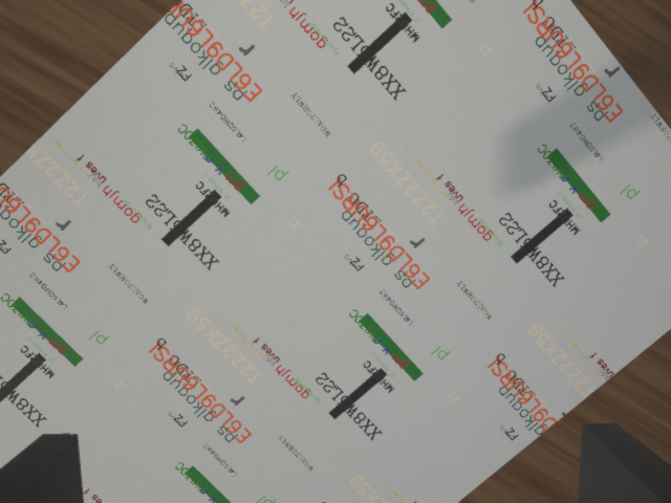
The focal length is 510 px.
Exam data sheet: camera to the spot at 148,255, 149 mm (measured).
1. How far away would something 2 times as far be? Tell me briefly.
It works out to 298 mm.
